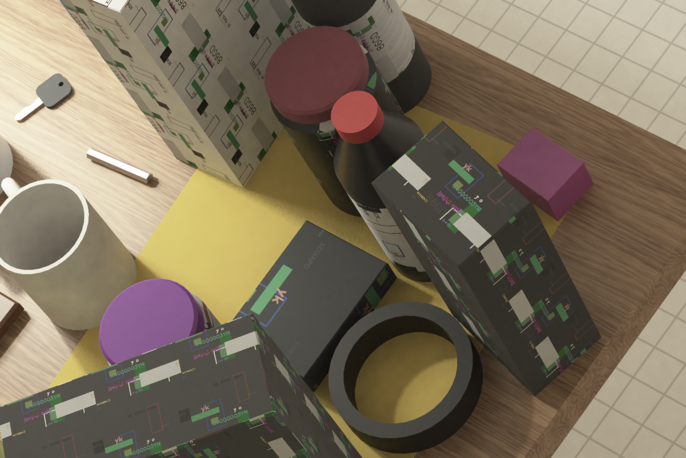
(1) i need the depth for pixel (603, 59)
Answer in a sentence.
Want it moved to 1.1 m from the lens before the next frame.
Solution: Seen from the camera, pixel (603, 59) lies at a depth of 2.81 m.
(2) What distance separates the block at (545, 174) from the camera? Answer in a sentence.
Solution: The block at (545, 174) has a depth from the camera of 1.64 m.
